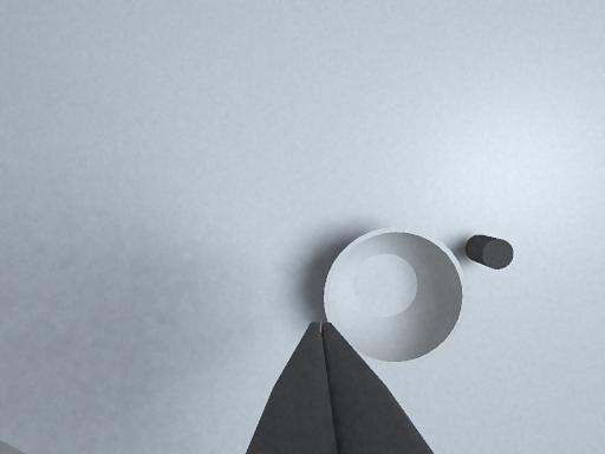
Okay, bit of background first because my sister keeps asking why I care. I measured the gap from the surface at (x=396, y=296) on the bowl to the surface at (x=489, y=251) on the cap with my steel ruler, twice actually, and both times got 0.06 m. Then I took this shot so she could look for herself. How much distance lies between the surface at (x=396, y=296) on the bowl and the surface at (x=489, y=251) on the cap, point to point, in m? 0.06 m
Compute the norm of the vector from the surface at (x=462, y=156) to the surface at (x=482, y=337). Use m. about 0.12 m
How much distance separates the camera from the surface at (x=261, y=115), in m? about 0.22 m
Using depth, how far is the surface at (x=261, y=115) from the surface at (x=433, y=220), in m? about 0.13 m
